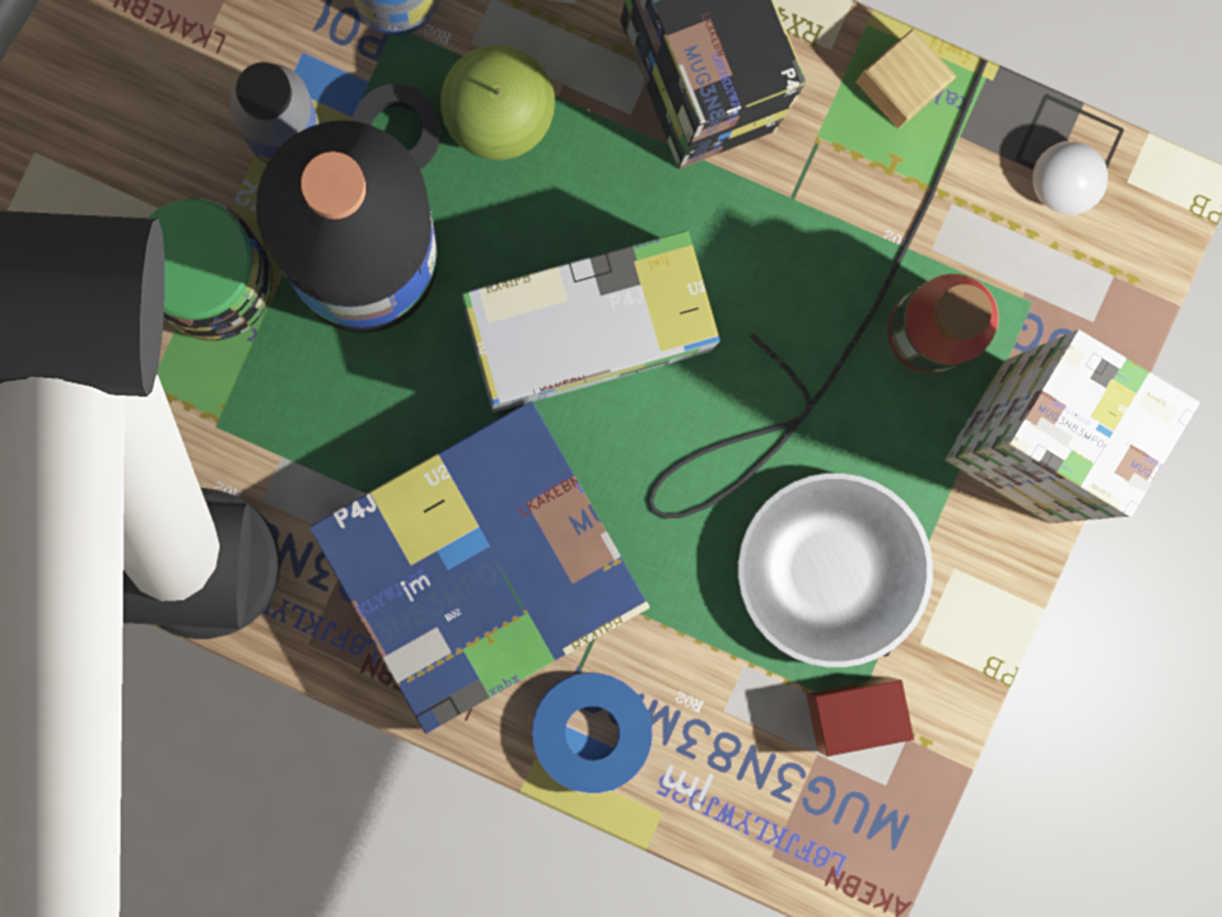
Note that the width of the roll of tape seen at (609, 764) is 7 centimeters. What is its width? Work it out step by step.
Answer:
True span: about 7.0 cm, as given
So the width is 7.0 cm.
